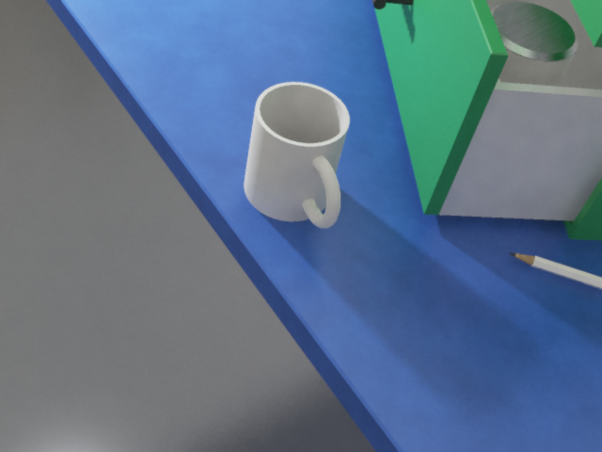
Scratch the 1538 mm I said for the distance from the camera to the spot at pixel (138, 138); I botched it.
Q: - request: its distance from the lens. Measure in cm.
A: 162.7
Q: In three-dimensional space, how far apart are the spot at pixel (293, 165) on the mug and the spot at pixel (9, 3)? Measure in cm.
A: 154
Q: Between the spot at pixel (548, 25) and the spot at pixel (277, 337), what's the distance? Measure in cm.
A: 86.3
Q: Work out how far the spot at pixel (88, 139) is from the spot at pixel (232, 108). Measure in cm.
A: 100.5
